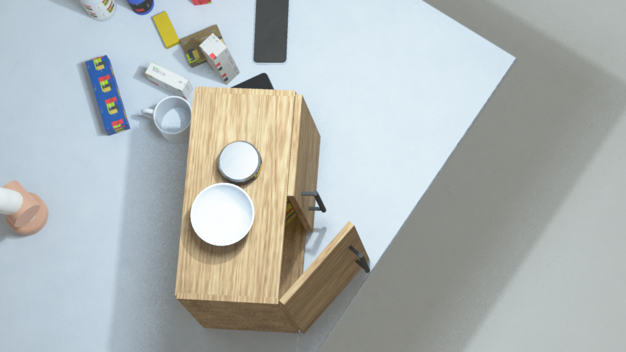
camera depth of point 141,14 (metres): 4.95
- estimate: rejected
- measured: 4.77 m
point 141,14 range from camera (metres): 4.77
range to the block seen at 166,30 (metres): 4.75
